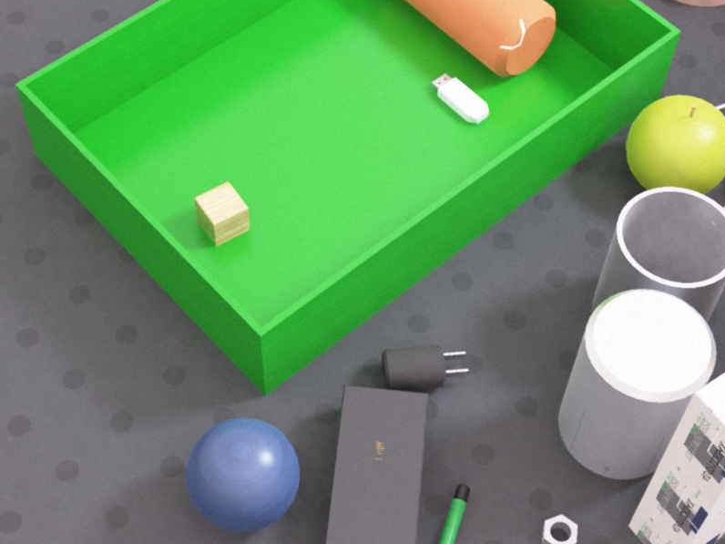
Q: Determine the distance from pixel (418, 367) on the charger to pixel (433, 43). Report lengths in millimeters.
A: Just about 298 millimeters.
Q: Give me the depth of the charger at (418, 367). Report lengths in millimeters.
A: It's 831 millimeters away.
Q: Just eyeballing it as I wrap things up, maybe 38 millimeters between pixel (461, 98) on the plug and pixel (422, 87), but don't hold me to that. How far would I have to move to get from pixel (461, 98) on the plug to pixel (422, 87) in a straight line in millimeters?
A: 35 millimeters or so.
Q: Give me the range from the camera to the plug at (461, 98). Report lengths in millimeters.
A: That's 968 millimeters.
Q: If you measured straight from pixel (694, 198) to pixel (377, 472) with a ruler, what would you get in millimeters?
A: Estimated: 263 millimeters.
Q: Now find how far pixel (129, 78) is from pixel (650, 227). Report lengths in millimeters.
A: I'd say 386 millimeters.
